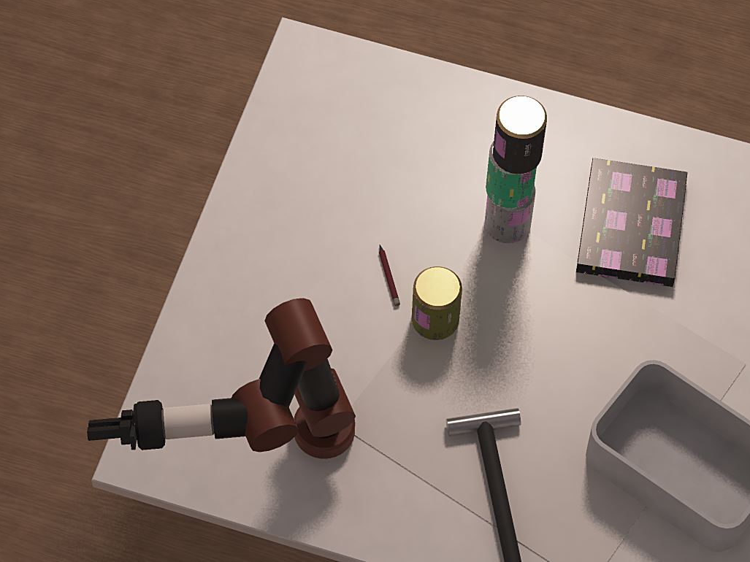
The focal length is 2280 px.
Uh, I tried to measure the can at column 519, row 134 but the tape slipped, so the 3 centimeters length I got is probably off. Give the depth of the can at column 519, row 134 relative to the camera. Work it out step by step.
Actual size ≈ 12.2 cm
Endpoints: (513, 173), (524, 95)
Apparent size = √((524 - 513)² + (173 - 95)²) = 79 px
Depth = focal length × actual size / apparent size = 2280 × 12.2 / 79 = 352.1 cm
